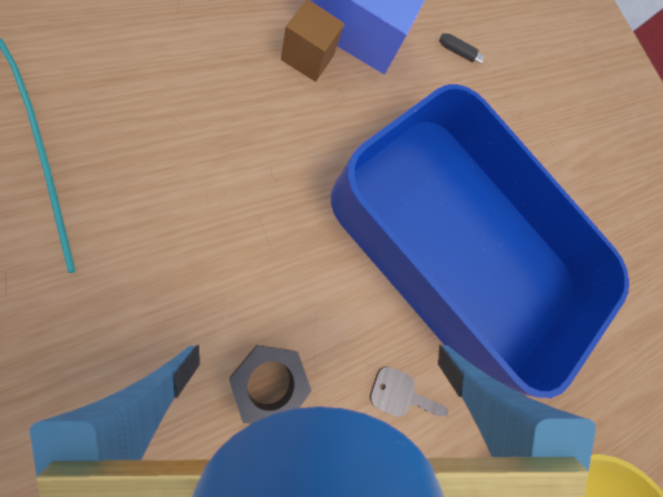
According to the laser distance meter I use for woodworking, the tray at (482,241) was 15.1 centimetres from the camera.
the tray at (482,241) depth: 15.1 centimetres.
